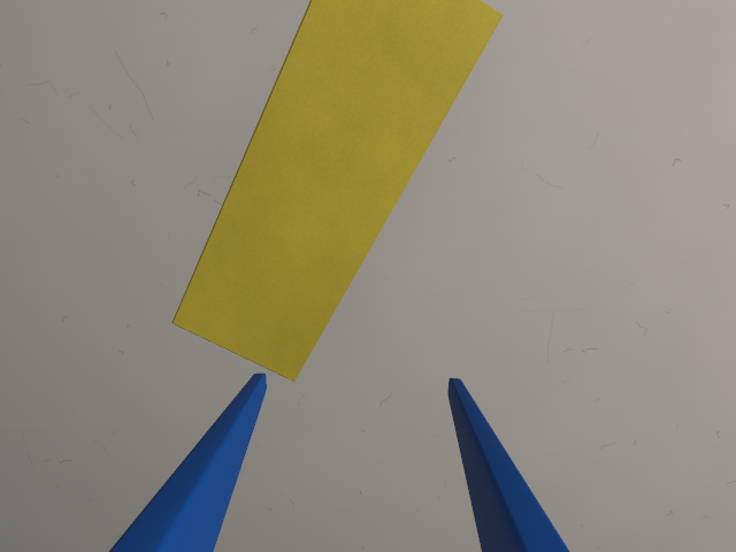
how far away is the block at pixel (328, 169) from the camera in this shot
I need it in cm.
15.2 cm
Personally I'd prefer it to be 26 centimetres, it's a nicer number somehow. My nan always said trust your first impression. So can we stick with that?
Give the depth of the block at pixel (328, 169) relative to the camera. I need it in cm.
15.2 cm
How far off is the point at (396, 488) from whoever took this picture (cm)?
26.5 cm
